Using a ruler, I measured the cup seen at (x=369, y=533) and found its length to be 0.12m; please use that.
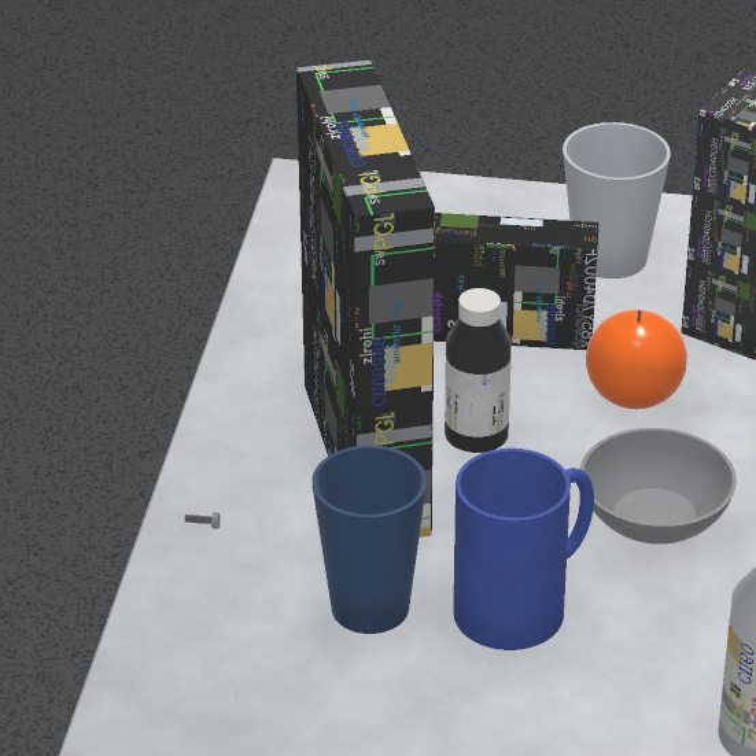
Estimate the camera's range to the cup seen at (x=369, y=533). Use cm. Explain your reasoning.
Real size ≈ 12.0 cm (from the question)
Edge pixels: (369, 446), (369, 633)
Apparent size = 633 − 446 = 187 px
Focal length ≈ 2660 px
Depth = focal length × real size ÷ apparent size = 2660 × 12.0 ÷ 187 = 170.7 cm
